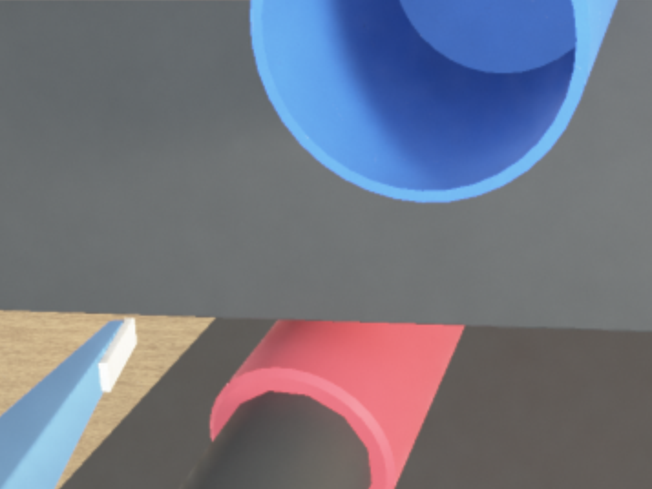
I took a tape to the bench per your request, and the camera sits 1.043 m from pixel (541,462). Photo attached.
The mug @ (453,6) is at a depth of 0.387 m.
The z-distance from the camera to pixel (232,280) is 0.51 m.
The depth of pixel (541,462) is 1.043 m.
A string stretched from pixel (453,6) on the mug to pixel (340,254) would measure 0.15 m.
